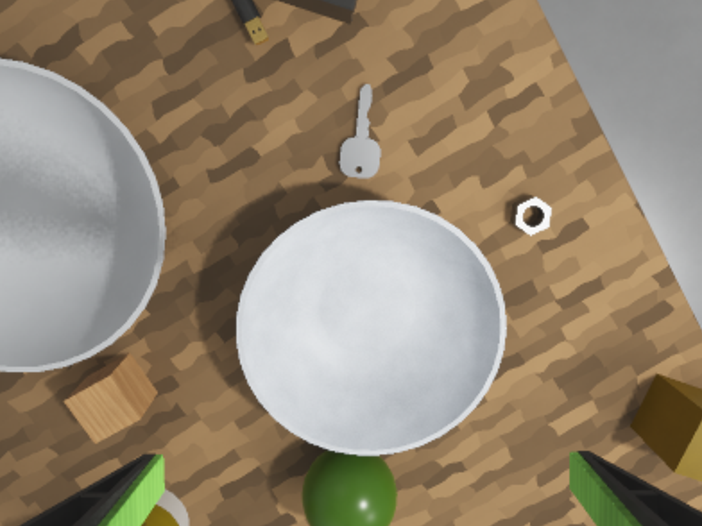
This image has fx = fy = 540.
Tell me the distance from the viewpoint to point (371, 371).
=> Approximately 33.8 cm.
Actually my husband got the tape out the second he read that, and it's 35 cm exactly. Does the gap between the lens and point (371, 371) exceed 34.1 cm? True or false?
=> True.
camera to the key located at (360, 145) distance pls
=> Approximately 31.6 cm.
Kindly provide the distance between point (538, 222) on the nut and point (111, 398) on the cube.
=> Approximately 27.3 cm.
